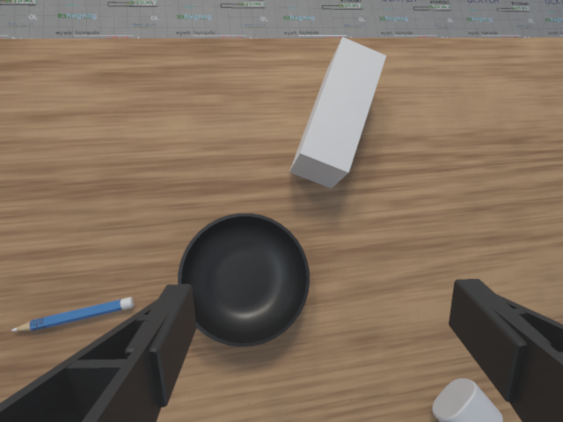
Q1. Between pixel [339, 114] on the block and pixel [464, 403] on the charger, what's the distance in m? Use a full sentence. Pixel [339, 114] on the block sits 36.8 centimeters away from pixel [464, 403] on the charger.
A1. Measured point to point, pixel [339, 114] on the block and pixel [464, 403] on the charger are 0.368 metres apart.

